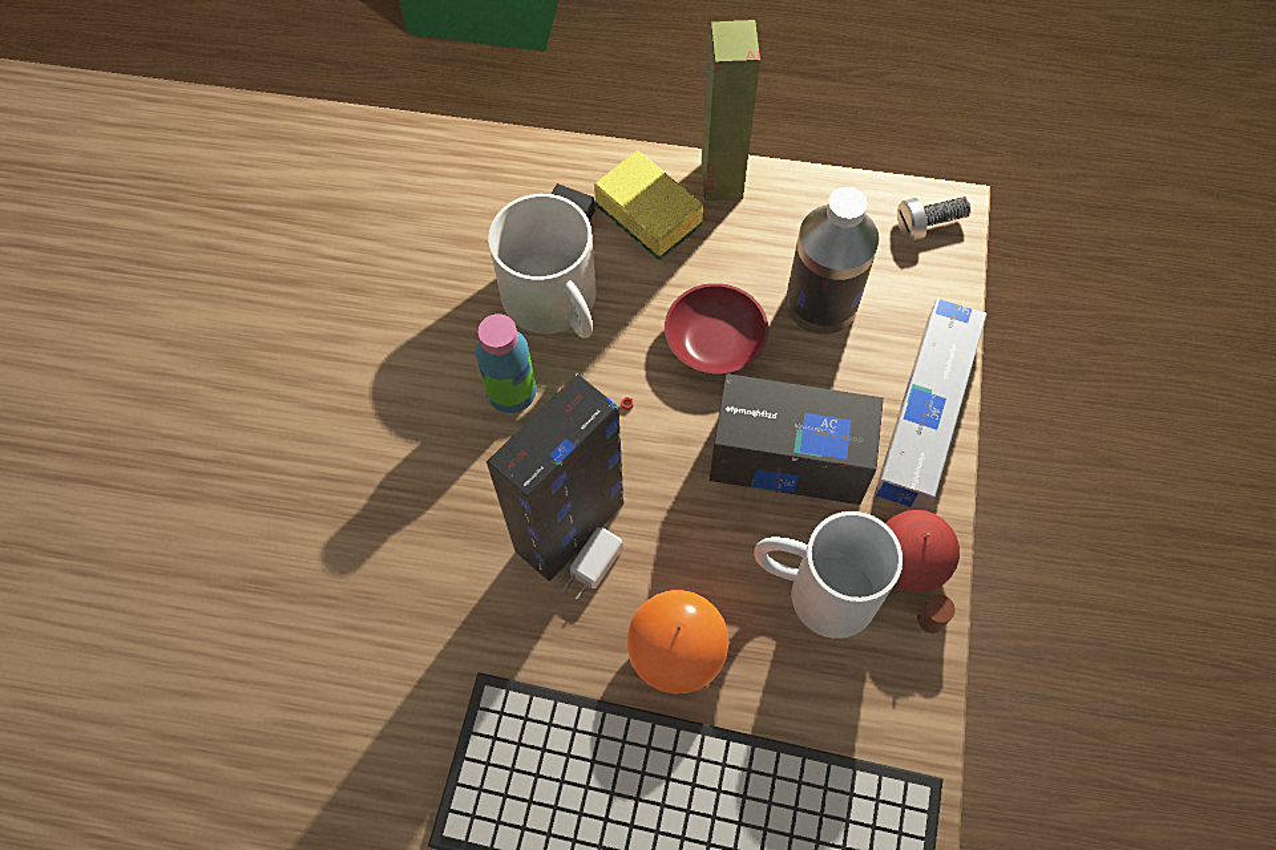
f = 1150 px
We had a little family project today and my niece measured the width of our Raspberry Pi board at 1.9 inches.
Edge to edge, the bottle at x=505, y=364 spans 1.6 inches.
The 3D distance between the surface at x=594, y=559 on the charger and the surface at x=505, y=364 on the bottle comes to 6.8 inches.
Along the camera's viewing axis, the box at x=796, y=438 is 35.3 inches out.
